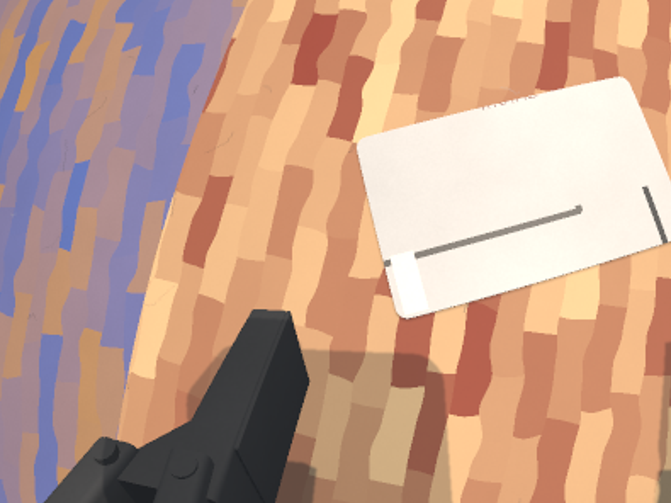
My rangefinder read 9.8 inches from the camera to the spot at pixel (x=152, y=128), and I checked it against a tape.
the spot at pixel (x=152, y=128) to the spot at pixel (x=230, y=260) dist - 3.1 inches
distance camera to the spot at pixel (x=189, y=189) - 9.3 inches
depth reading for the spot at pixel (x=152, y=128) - 9.8 inches
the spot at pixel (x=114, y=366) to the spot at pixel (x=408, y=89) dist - 6.8 inches
